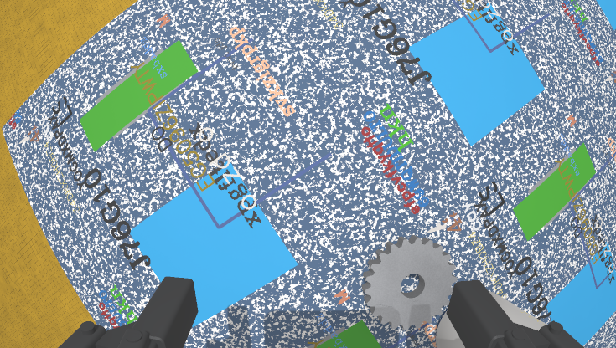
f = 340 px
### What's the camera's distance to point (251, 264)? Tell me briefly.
Measured from the camera, point (251, 264) is 7.2 inches away.

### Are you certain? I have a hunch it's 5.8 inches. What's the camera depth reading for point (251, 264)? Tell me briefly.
The camera depth at point (251, 264) is 7.2 inches.

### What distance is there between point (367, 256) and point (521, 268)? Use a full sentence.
The segment joining point (367, 256) and point (521, 268) has a length of 4.2 inches.

